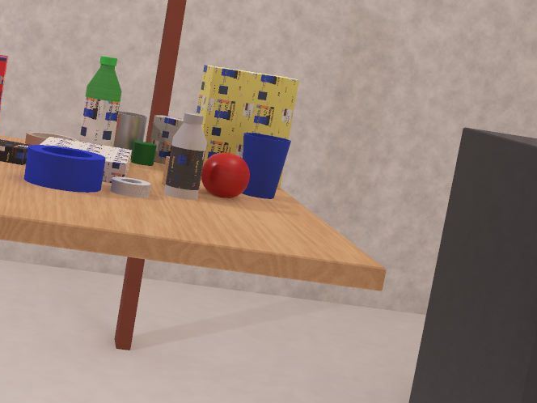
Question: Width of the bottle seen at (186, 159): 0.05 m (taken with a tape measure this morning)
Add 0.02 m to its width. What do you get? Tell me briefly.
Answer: It works out to 0.07 m.

